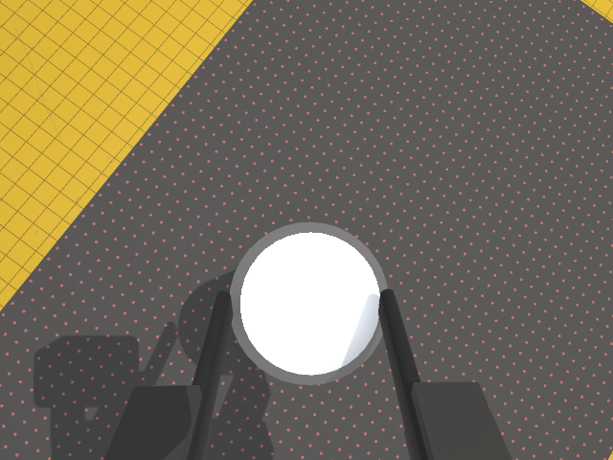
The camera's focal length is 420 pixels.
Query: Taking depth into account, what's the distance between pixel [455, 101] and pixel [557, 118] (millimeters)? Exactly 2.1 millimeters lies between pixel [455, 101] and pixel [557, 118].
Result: That 2.1 millimeters doesn't fit this picture. I'd estimate 75 millimeters.
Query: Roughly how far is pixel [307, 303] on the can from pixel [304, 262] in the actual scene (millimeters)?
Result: Approximately 13 millimeters.
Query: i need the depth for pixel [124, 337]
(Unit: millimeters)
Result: Approximately 256 millimeters.
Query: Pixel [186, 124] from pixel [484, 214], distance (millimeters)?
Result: Approximately 206 millimeters.
